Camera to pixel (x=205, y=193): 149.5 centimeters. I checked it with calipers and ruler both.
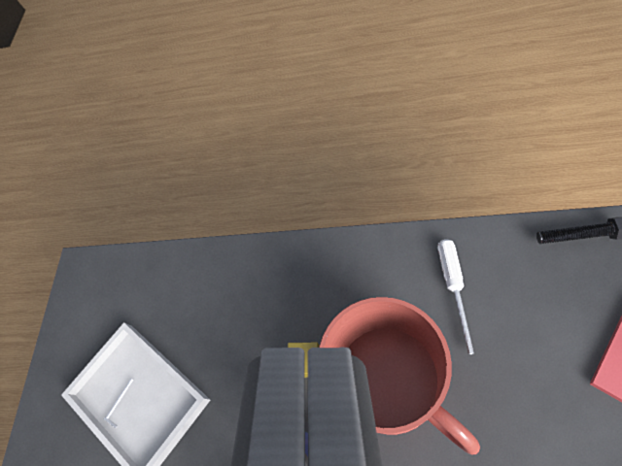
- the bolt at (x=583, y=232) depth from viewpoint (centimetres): 44
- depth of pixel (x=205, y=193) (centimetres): 149.5
